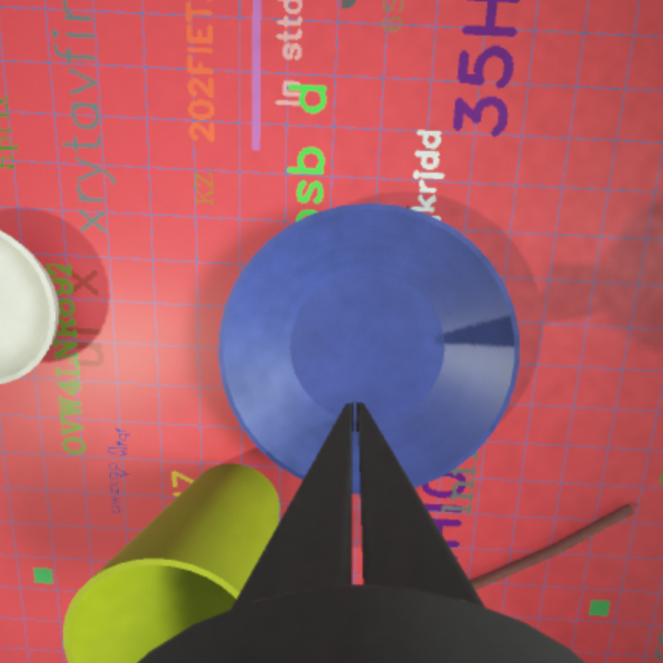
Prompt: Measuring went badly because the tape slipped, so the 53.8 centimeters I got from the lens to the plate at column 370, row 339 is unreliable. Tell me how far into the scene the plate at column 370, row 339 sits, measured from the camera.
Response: about 21.4 centimeters

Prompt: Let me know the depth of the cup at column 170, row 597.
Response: about 21.8 centimeters

